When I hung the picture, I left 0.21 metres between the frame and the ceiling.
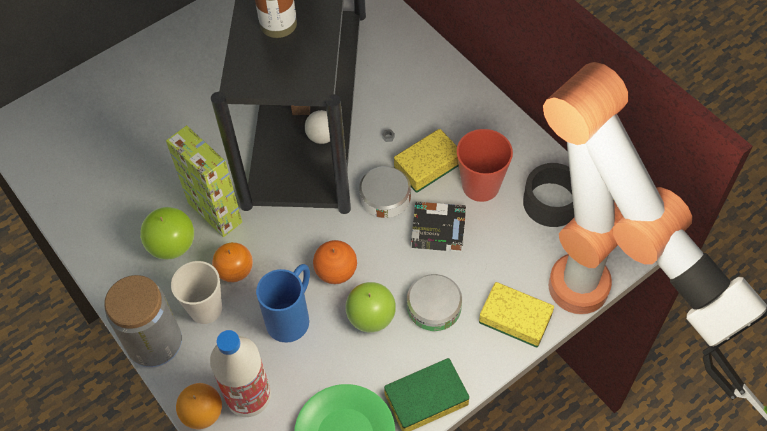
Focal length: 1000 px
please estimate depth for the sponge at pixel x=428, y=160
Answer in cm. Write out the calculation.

Actual size ~ 10.1 cm
Edges: (405, 174), (454, 143)
Size in the image = sqrt((454 - 405)**2 + (174 - 143)**2) = 58 px
Distance from the camera = focal length * actual size / size in the image = 1000 * 10.1 / 58 = 174.1 cm
